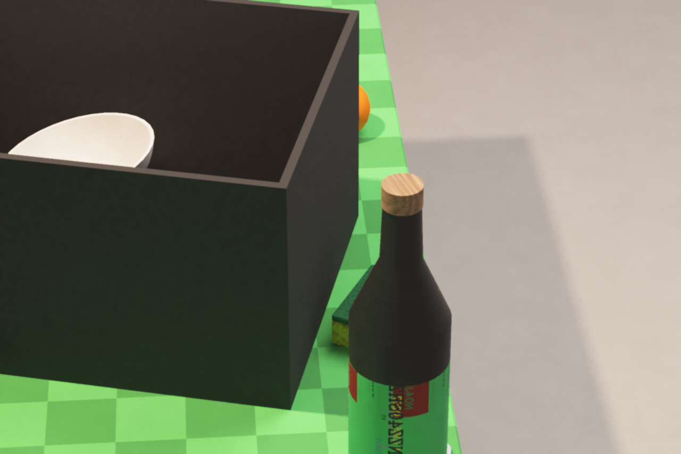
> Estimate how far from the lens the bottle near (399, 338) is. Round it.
The depth is 1.5 m.
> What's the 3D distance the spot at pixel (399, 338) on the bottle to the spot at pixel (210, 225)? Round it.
roughly 0.2 m
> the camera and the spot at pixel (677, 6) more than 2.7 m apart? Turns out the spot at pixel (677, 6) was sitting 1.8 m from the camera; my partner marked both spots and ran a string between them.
No
